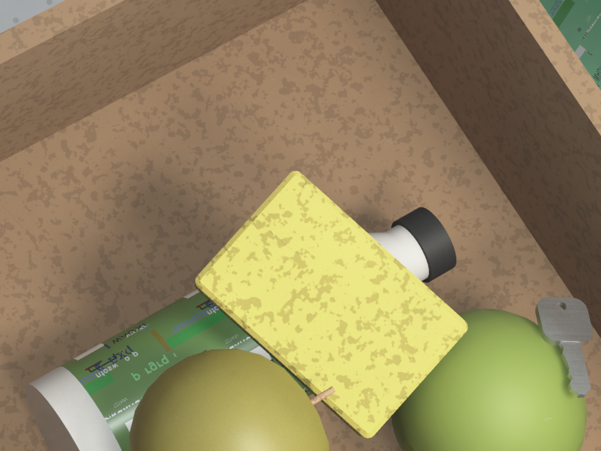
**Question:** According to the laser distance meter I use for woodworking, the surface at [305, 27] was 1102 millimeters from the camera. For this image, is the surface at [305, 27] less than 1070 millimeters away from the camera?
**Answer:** no

